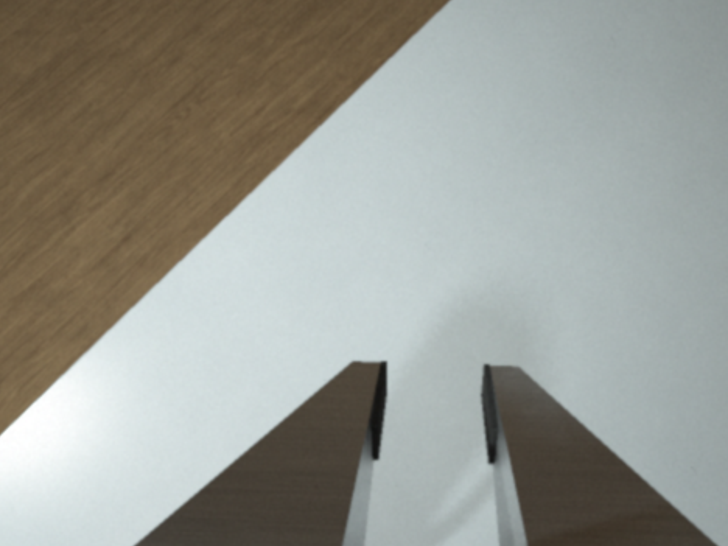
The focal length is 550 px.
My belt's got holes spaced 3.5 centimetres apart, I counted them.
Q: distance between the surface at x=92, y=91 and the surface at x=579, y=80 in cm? approx. 118.7 centimetres
